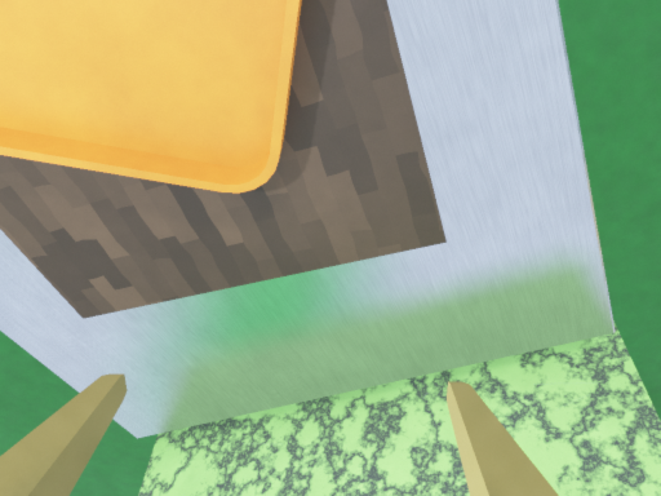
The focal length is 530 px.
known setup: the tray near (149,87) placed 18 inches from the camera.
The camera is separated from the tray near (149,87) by 18 inches.
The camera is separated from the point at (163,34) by 17 inches.
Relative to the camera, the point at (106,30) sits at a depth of 17 inches.
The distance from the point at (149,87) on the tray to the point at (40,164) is 6 inches.
